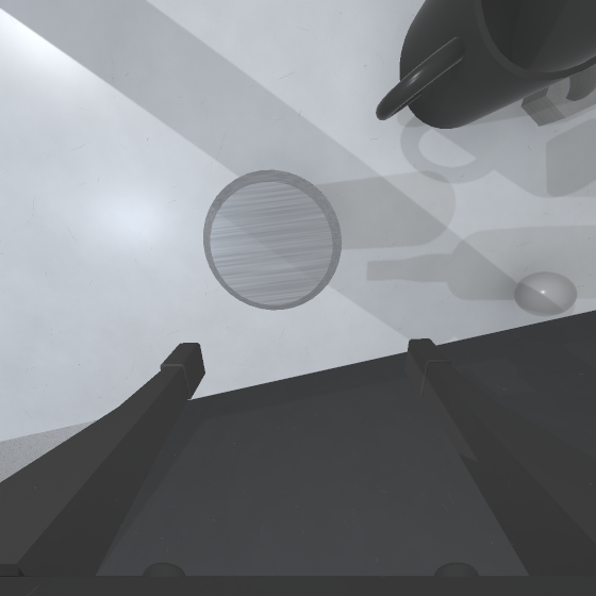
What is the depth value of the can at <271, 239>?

9 cm.

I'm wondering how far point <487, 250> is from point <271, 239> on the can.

22.7 cm.

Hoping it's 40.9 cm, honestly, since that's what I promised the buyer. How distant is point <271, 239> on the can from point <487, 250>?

22.7 cm.

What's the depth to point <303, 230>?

8.9 cm.

